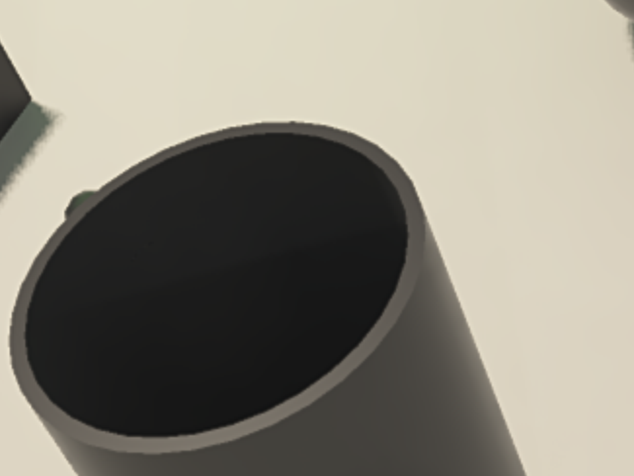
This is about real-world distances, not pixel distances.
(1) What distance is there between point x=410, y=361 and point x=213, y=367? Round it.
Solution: 8 cm
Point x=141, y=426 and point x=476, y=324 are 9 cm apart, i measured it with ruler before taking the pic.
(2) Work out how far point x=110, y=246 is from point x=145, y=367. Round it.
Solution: 3 cm
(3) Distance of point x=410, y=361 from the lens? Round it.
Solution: 27 cm
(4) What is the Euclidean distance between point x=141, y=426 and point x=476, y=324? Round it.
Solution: 9 cm
